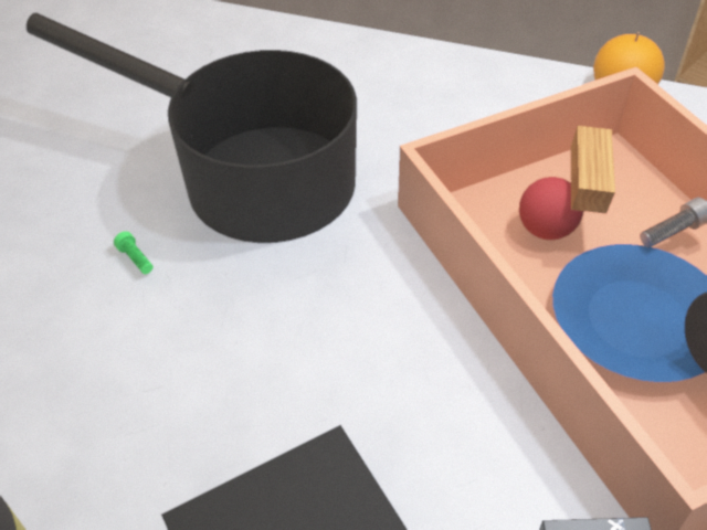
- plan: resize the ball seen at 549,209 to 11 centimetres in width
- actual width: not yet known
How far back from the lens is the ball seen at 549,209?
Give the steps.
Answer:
Real size: about 4.7 cm
Endpoints: (521, 221), (570, 199)
Size in pixels = sqrt((570 - 521)^2 + (221 - 199)^2) = 54 px
Focal length: about 820 px
Distance = focal length * real size / size in pixels = 820 * 4.7 / 54 = 71.4 cm
